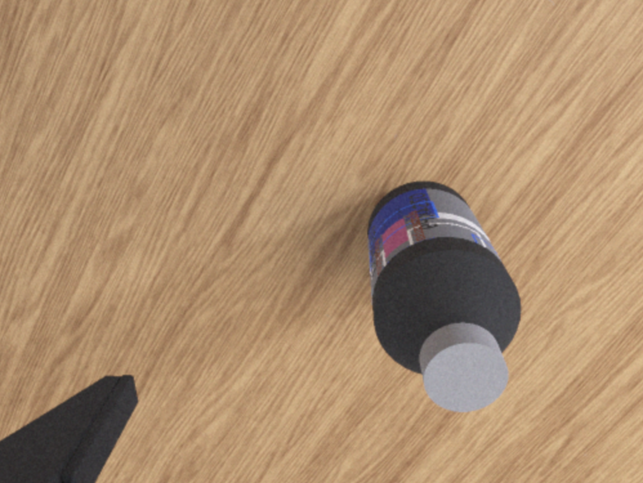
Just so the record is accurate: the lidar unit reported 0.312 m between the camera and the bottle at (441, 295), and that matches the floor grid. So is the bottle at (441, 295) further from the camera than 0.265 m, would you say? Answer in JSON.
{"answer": true}

